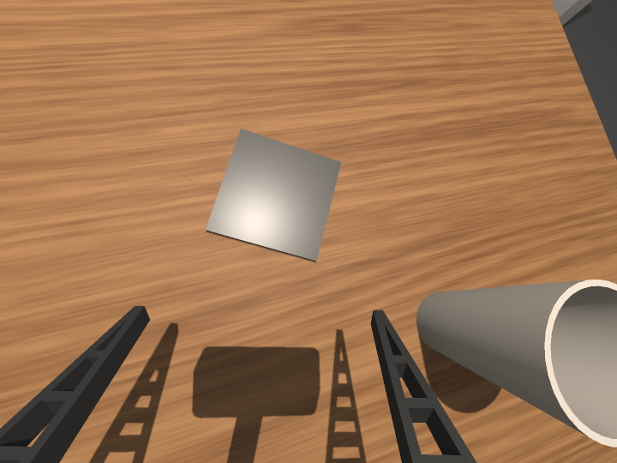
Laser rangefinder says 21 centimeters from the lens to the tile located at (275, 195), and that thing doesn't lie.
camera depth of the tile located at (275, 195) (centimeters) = 21
